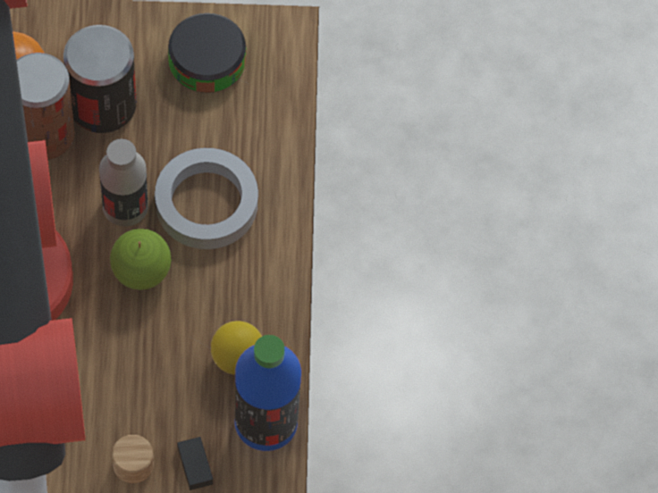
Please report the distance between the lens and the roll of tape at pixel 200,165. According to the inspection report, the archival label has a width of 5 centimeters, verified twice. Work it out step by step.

Real size ≈ 10.7 cm
Edges: (156, 198), (257, 198)
Size in the image = 257 - 156 = 101 px
Focal length ≈ 2550 px
Depth = focal length * real size / size in the image = 2550 * 10.7 / 101 = 270.1 cm
